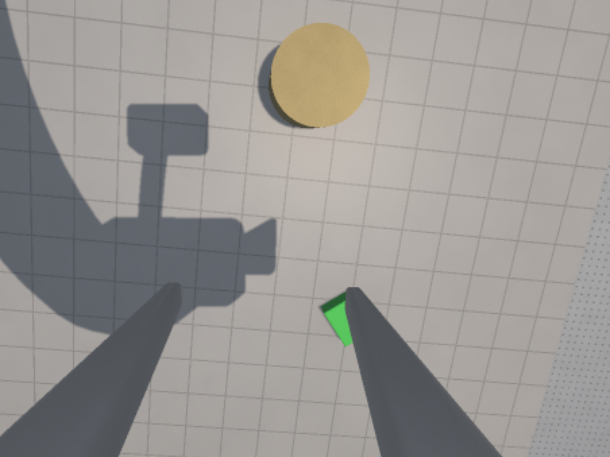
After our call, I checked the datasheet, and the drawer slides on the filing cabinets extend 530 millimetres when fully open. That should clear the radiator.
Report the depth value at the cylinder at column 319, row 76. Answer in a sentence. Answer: The camera is separated from the cylinder at column 319, row 76 by 231 millimetres.
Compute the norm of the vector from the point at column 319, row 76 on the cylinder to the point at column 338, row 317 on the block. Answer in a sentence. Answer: The distance from the point at column 319, row 76 on the cylinder to the point at column 338, row 317 on the block is 168 millimetres.
